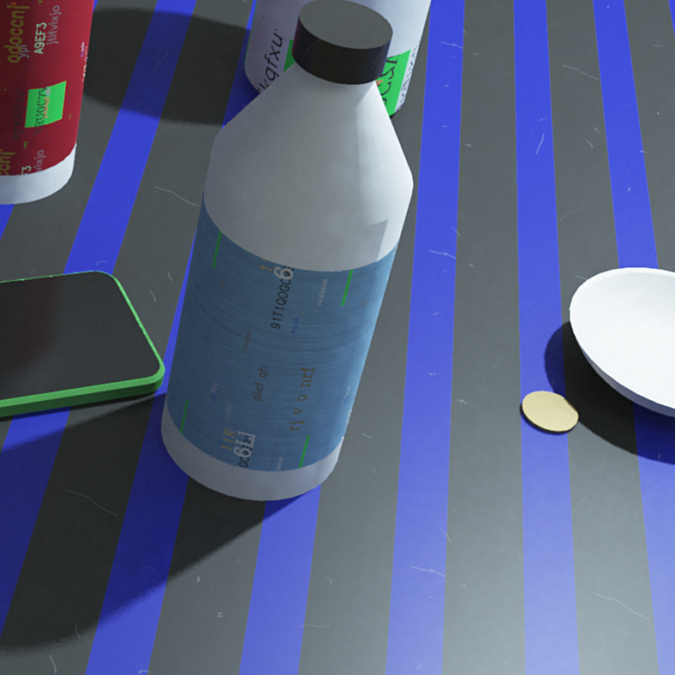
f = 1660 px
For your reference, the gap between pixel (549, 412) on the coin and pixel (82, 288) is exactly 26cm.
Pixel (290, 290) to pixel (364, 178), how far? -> 6cm
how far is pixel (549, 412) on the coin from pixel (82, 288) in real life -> 26cm
